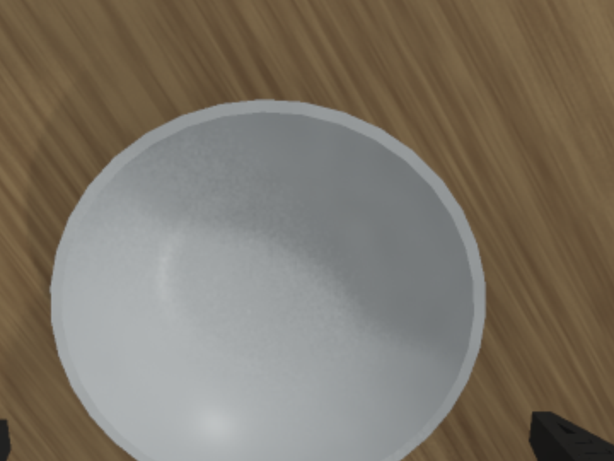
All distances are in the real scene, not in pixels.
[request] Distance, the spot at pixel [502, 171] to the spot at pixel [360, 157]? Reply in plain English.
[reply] The straight-line distance between the spot at pixel [502, 171] and the spot at pixel [360, 157] is 47 millimeters.
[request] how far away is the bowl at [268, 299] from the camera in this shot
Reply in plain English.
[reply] Seen from the camera, the bowl at [268, 299] lies at a depth of 232 millimeters.
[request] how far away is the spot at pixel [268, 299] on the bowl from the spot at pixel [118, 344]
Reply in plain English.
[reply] The straight-line distance between the spot at pixel [268, 299] on the bowl and the spot at pixel [118, 344] is 46 millimeters.
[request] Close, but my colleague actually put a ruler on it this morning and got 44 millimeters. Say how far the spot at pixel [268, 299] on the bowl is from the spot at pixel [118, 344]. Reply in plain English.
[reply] A straight line from the spot at pixel [268, 299] on the bowl to the spot at pixel [118, 344] would be 44 millimeters long.
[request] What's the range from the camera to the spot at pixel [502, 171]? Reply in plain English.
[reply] The camera is separated from the spot at pixel [502, 171] by 219 millimeters.
